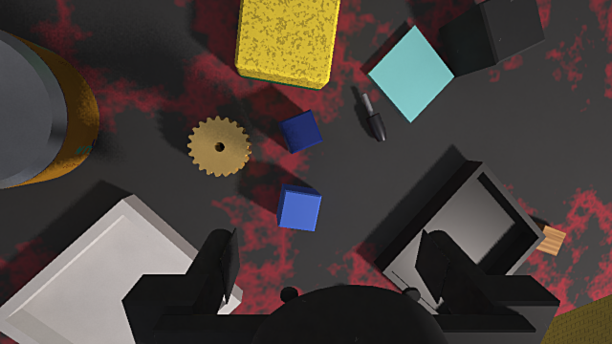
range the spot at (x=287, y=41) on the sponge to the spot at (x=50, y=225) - 7.8 inches
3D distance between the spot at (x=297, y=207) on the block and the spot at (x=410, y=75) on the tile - 5.2 inches
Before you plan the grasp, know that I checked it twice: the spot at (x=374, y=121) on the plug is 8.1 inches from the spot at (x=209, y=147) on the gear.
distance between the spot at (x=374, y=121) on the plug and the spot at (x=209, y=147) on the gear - 8.1 inches
